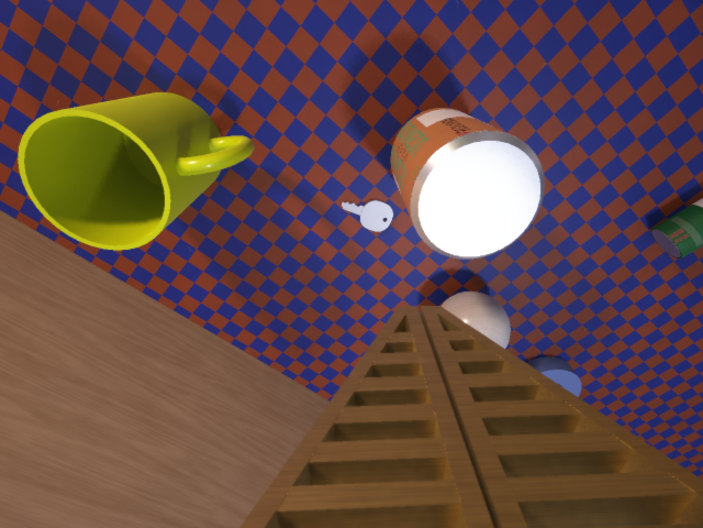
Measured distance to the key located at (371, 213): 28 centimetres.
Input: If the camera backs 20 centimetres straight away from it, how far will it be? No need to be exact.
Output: 48 centimetres.
